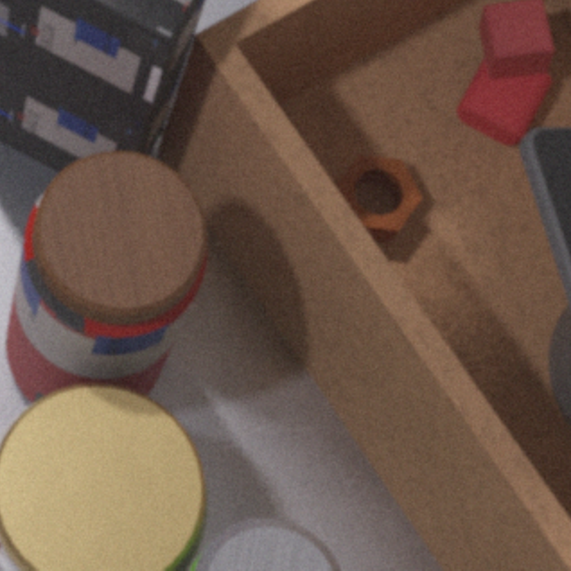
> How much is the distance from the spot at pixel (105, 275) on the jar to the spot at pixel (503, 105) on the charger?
25.6 cm
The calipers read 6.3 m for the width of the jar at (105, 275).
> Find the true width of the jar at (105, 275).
That 6.3 m doesn't fit this picture. I'd estimate 6.3 cm.
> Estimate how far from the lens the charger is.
89.3 cm
